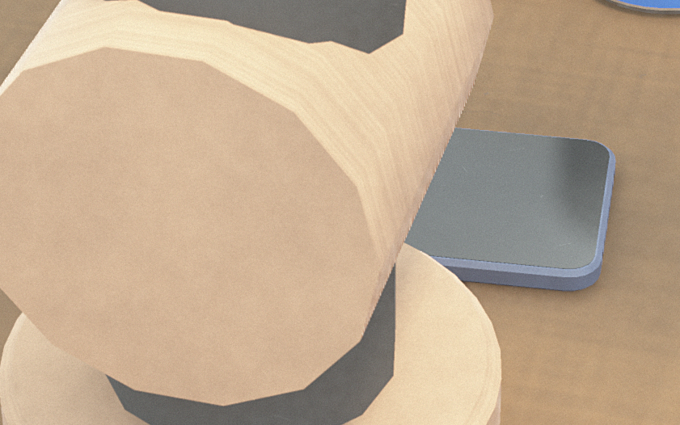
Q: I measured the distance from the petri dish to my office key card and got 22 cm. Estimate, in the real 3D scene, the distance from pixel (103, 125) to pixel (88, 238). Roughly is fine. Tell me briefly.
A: A straight line from pixel (103, 125) to pixel (88, 238) would be 3 cm long.
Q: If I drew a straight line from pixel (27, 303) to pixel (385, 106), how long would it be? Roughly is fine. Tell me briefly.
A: From pixel (27, 303) to pixel (385, 106) it is 10 cm.
